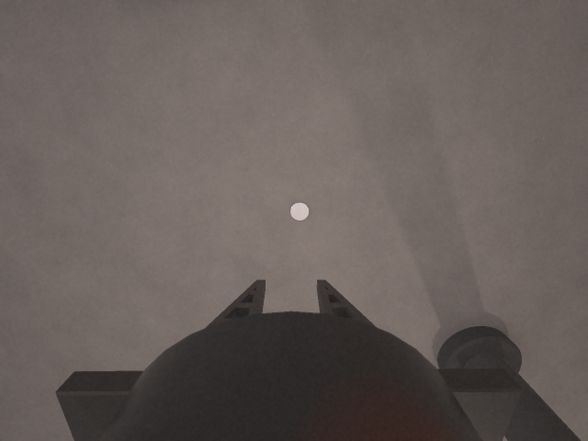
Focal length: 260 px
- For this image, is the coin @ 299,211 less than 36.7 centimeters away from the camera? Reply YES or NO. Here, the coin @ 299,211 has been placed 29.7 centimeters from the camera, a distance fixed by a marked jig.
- YES
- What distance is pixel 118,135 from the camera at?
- 27.5 centimeters
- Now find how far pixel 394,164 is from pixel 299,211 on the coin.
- 11.7 centimeters
